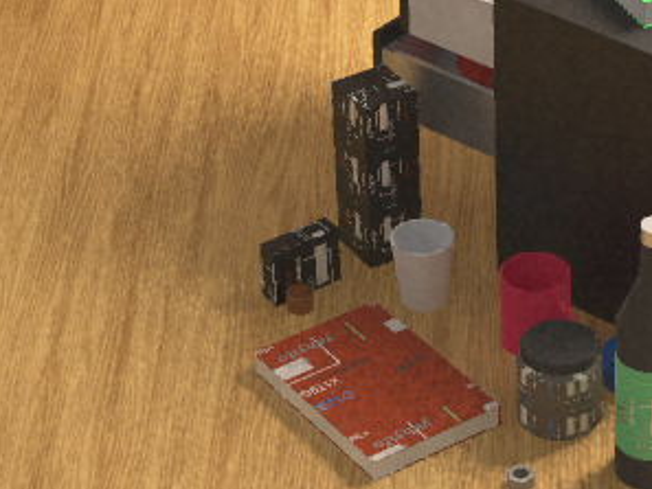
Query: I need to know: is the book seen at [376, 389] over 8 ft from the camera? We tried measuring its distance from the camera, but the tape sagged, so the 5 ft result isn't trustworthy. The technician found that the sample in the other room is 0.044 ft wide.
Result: Yes.
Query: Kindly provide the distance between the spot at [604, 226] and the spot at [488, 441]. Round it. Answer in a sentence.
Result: The 3D distance between the spot at [604, 226] and the spot at [488, 441] comes to 1 ft.
